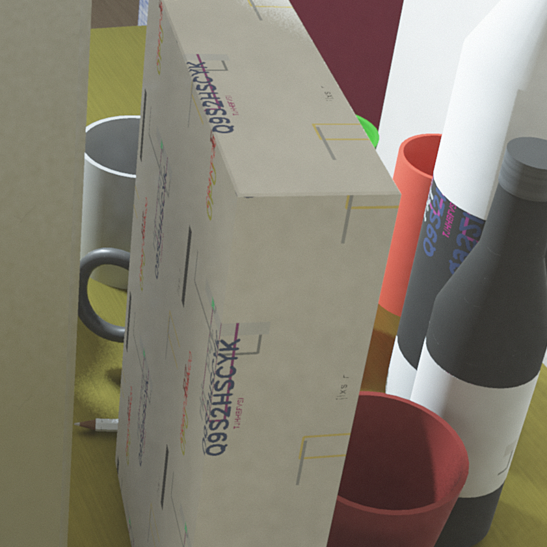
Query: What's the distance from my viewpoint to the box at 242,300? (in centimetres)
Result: Approximately 43 centimeters.
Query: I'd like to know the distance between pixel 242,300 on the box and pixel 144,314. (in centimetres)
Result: Approximately 17 centimeters.
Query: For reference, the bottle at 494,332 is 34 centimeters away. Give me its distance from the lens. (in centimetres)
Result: 34 centimeters.
